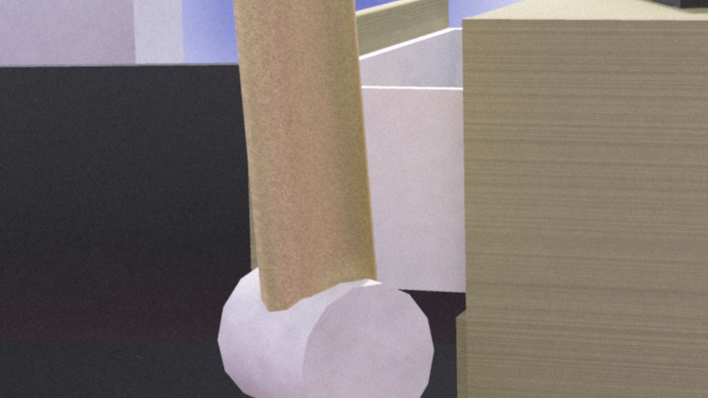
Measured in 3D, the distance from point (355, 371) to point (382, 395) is 2.3cm.
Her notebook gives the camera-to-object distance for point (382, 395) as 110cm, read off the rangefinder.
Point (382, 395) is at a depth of 110cm.
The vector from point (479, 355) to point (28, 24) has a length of 272.1cm.
